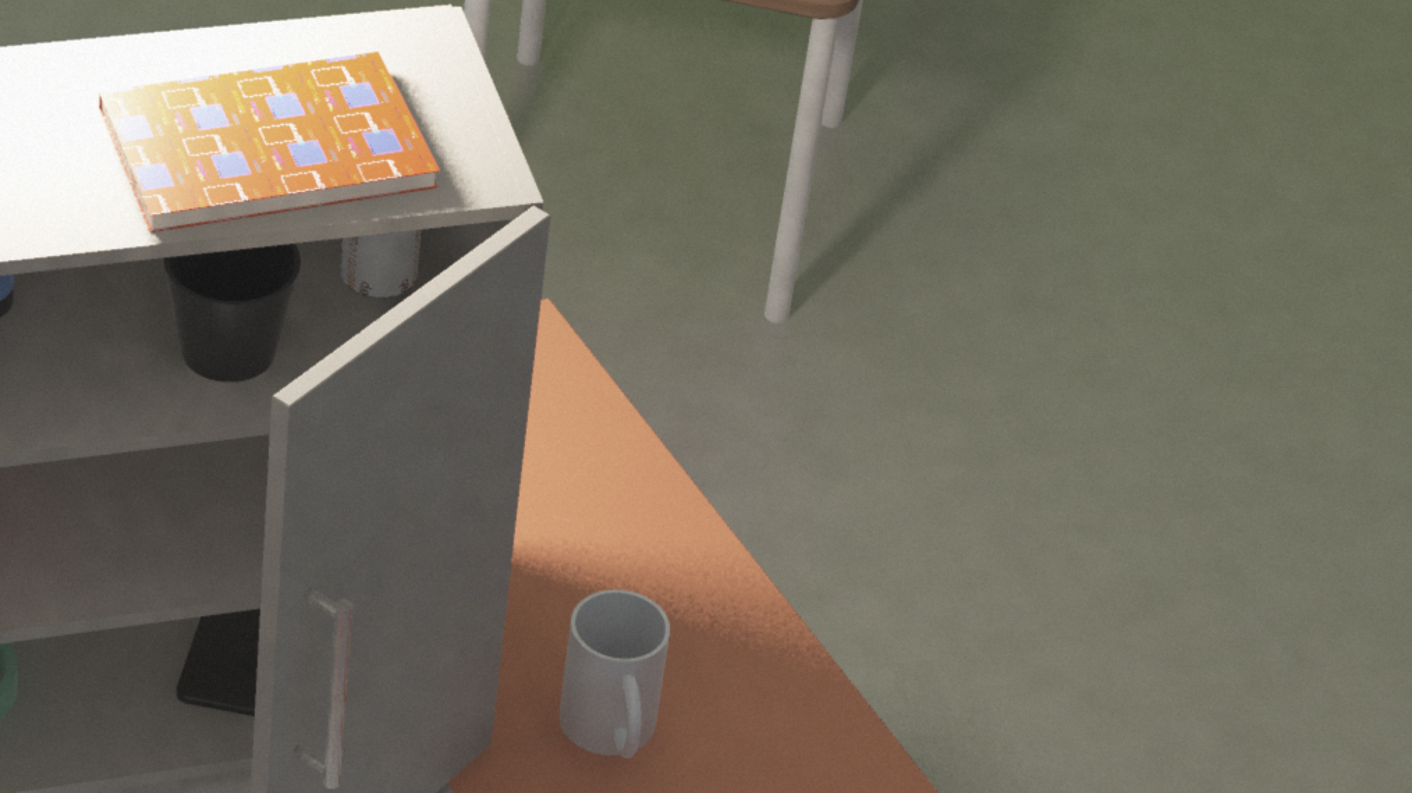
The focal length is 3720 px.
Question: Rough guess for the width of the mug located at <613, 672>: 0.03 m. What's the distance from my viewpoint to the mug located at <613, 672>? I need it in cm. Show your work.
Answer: Real size ≈ 7.0 cm
Edges: (566, 665), (662, 679)
Apparent size = √((662 − 566)² + (679 − 665)²) = 97 px
Depth = focal length × real size / apparent size = 3720 × 7.0 / 97 = 268.5 cm
